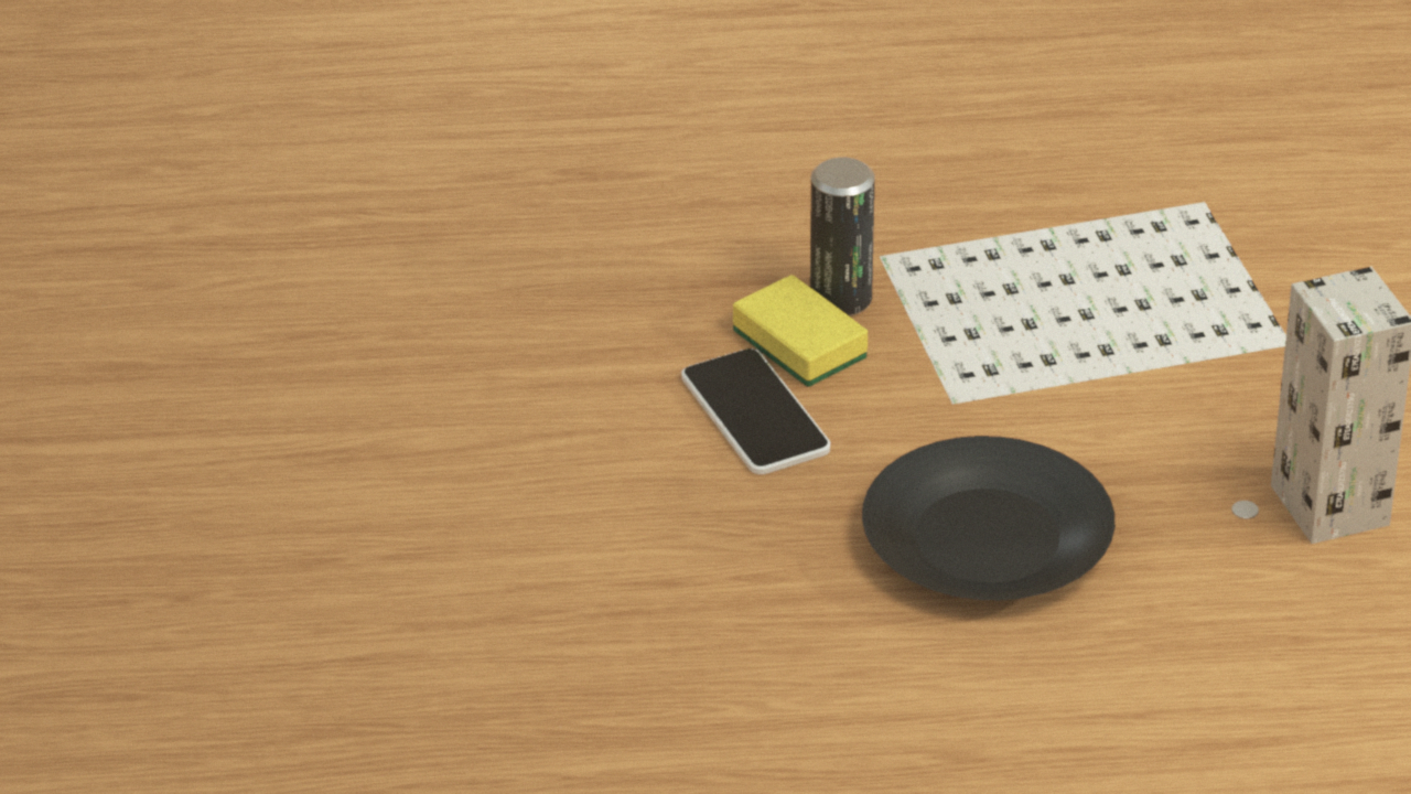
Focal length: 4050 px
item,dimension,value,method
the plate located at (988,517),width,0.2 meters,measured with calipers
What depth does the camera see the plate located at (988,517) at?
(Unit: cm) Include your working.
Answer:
Physical size ≈ 20.0 cm (as stated)
Opposite edges: (862, 517), (1115, 517)
Size in the image = 1115 - 862 = 253 px
Distance = focal length × physical size / size in the image = 4050 × 20.0 / 253 = 320.2 cm
